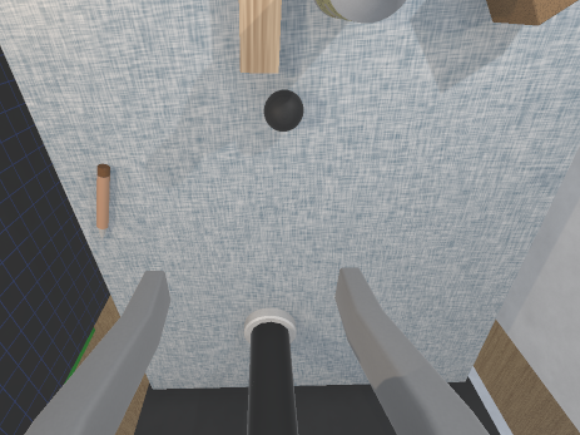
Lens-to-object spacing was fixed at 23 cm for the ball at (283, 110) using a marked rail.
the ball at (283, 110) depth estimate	23 cm
